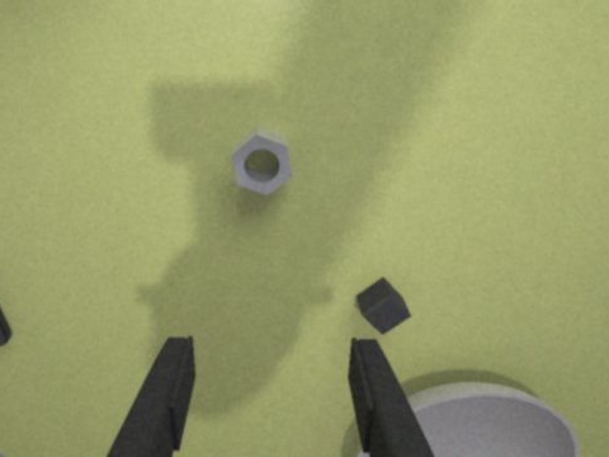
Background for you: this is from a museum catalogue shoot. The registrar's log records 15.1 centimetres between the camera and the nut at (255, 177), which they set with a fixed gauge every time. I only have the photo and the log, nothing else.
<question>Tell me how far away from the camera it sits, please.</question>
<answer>The stated value is 15.1 centimetres.</answer>
